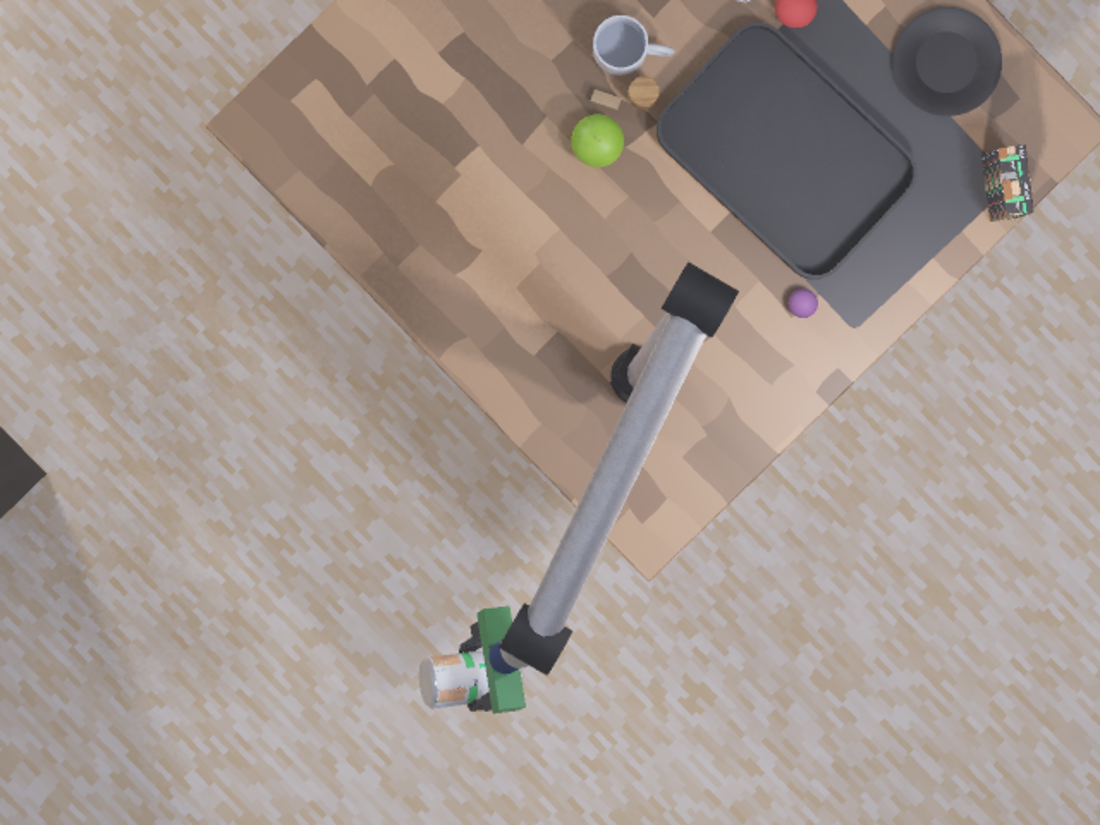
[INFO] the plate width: 15 cm
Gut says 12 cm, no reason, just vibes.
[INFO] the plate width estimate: 15 cm
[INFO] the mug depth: 487 cm
